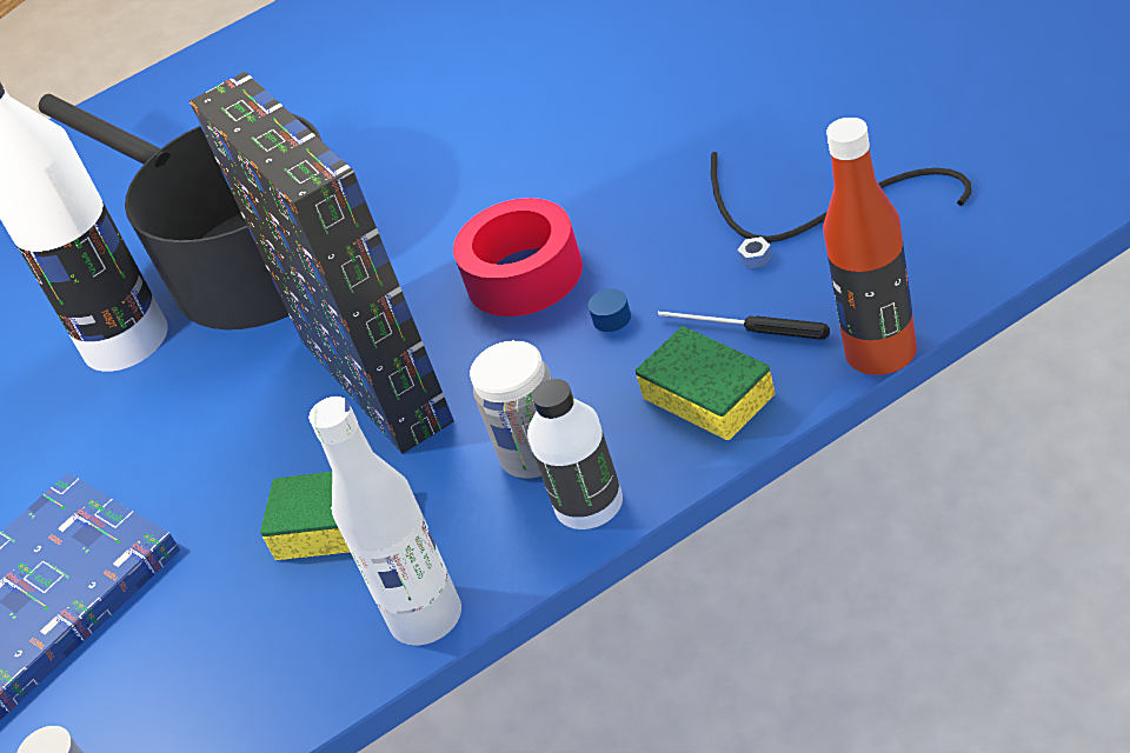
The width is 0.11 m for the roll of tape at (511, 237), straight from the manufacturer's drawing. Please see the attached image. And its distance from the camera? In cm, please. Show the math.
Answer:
Physical size ≈ 11.0 cm (as stated)
Endpoints: (462, 276), (574, 238)
Size in the image = √((574 - 462)² + (276 - 238)²) = 118 px
Focal length ≈ 1730 px
Depth = focal length × physical size / size in the image = 1730 × 11.0 / 118 = 161.3 cm
